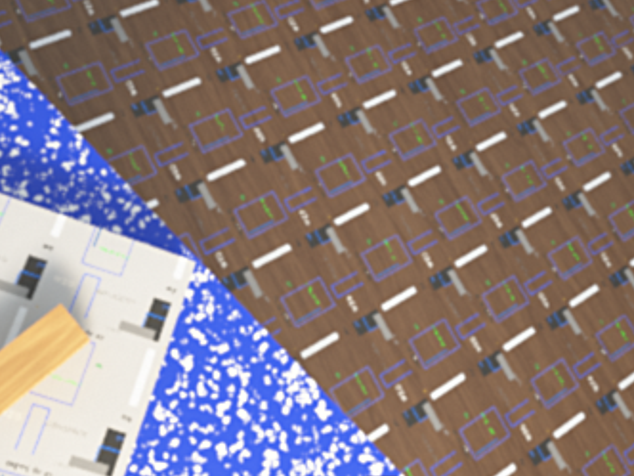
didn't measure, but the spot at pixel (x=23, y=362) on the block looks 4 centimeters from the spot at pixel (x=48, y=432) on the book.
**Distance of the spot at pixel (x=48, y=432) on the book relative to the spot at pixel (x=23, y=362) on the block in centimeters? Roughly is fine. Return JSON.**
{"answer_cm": 5}

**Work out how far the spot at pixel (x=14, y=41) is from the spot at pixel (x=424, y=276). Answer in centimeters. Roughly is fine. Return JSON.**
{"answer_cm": 82}

